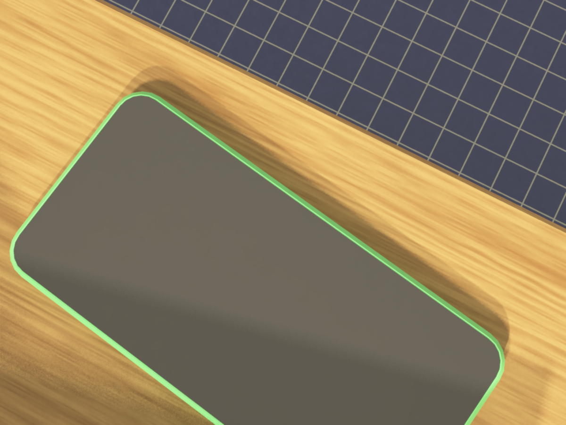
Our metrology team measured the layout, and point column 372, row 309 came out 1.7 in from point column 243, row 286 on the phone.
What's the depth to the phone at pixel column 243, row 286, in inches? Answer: Approx. 8.1 in.
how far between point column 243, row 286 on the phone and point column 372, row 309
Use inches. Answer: 1.7 in.
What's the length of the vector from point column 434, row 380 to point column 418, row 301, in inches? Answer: Approx. 1 in.
